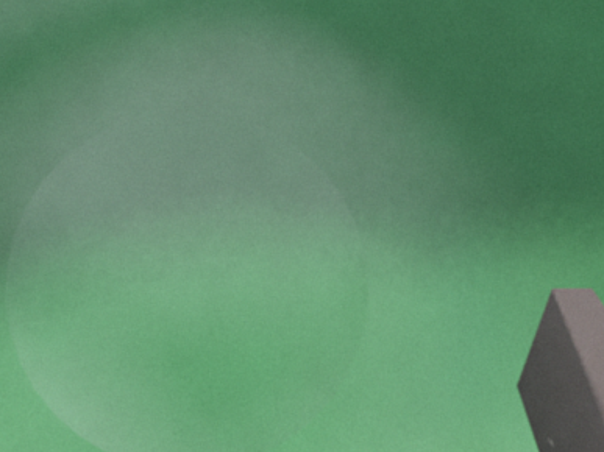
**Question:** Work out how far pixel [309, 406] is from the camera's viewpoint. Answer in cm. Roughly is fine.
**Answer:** It's about 18 cm away.

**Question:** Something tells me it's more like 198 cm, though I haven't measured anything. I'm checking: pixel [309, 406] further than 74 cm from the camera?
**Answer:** No

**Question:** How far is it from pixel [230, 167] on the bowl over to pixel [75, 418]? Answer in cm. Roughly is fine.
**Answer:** ~6 cm

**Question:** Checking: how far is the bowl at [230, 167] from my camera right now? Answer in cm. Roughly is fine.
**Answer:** I'd say 17 cm.

